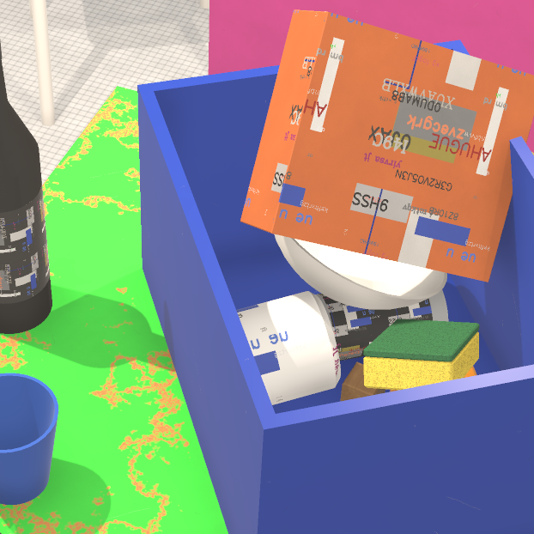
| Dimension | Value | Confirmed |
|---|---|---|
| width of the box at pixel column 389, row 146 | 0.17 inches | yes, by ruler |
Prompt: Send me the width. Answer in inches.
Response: Roughly 8.6 inches. The 0.17 inches figure must have the wrong number or unit.

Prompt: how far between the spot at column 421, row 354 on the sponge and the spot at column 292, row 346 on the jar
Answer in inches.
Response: about 4.8 inches

